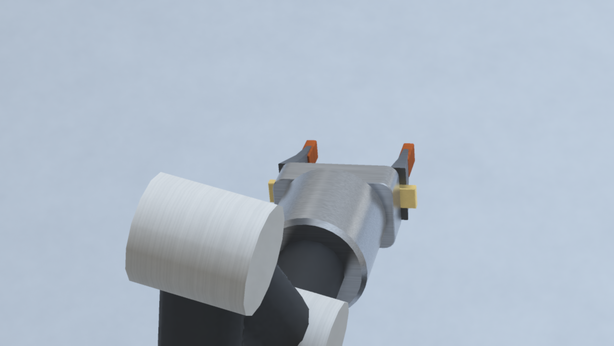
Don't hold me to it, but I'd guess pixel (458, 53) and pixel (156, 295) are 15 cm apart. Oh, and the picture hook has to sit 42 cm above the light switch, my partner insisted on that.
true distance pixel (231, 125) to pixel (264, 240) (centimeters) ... 88
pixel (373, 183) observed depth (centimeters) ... 97
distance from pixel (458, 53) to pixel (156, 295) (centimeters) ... 47
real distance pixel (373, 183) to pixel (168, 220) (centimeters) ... 27.9
